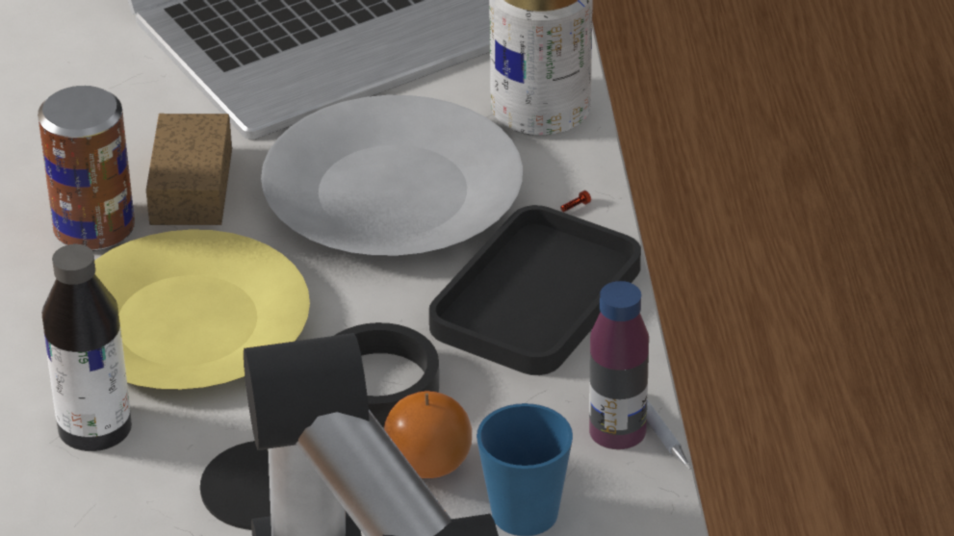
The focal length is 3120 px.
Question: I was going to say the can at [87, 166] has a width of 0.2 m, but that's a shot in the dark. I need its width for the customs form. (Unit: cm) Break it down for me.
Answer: Distance ≈ 246.2 cm
Edges: (45, 173), (128, 162)
Size in the image = √((128 − 45)² + (173 − 162)²) = 84 px
Actual size = distance × size in the image / focal length = 246.2 × 84 / 3120 = 6.6 cm
